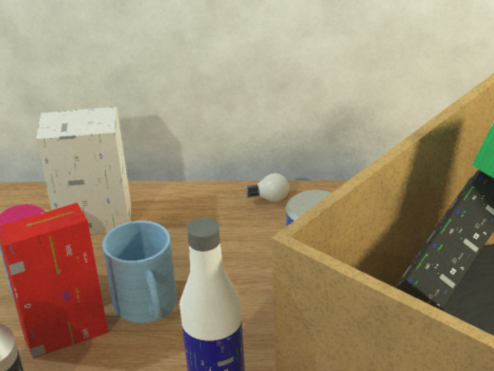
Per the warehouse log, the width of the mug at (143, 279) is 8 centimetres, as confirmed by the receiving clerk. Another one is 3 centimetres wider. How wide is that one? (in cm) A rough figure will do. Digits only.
11
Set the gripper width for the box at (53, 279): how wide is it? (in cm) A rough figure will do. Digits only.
10
